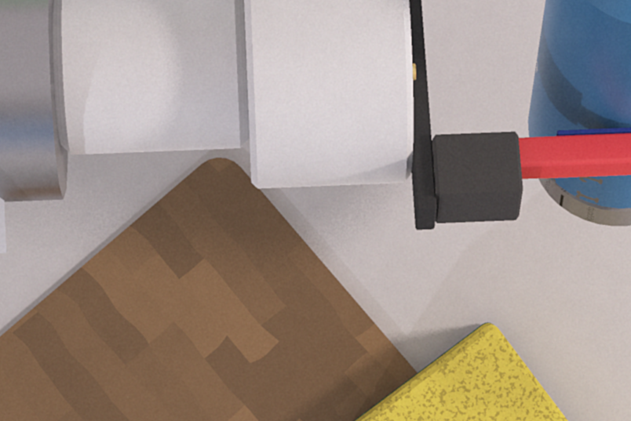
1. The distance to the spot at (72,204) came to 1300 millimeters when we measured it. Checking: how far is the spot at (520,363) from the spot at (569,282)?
It comes to 60 millimeters.
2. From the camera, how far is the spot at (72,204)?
The camera is 1300 millimeters from the spot at (72,204).
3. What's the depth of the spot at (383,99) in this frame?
Depth: 1053 millimeters.
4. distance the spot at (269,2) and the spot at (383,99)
I get 55 millimeters.
